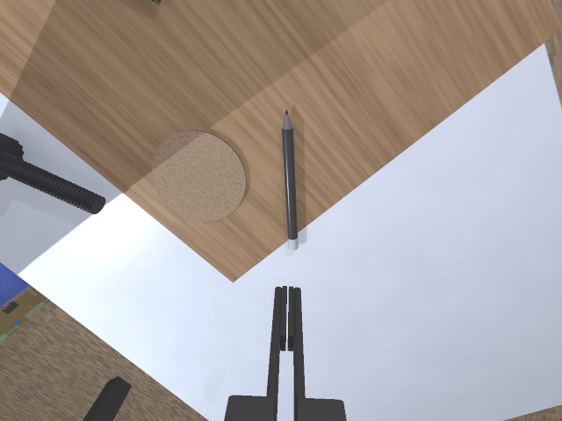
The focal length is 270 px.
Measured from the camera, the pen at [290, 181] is 25.7 centimeters away.
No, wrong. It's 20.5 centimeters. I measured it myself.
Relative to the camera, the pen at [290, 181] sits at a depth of 20.5 centimeters.
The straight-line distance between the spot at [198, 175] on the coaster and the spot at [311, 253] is 11.8 centimeters.
